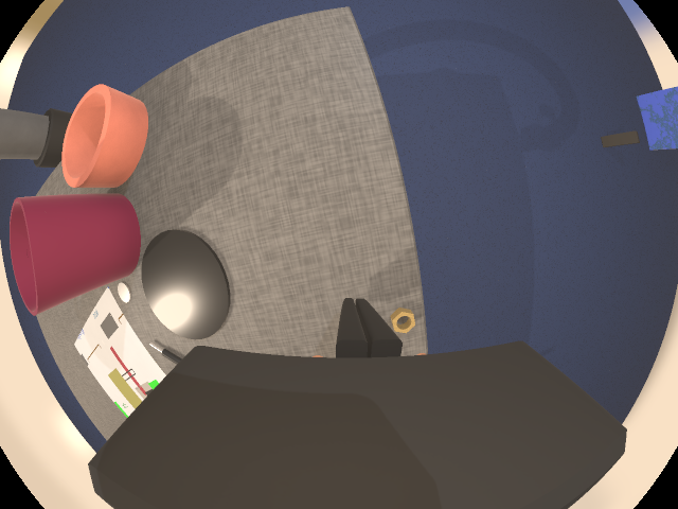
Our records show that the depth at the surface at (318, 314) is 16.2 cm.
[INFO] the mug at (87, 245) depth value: 9.8 cm
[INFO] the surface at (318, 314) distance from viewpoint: 16.2 cm
